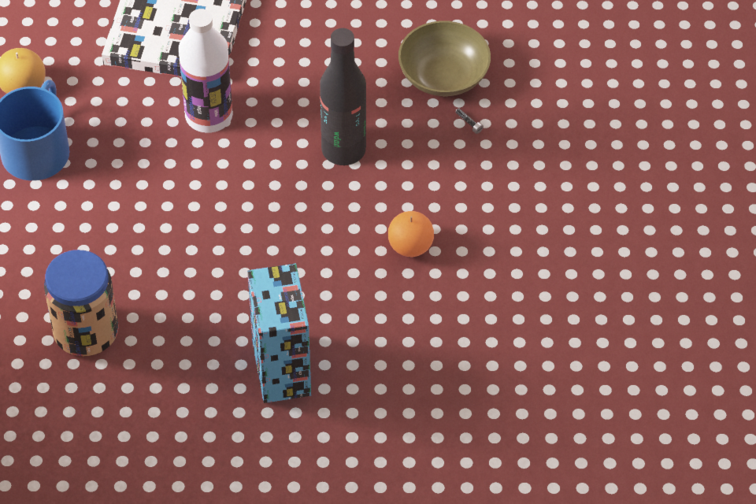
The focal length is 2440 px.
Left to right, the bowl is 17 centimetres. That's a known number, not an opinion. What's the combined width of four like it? 68 centimetres
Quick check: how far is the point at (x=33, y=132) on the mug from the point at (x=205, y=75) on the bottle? 36 centimetres
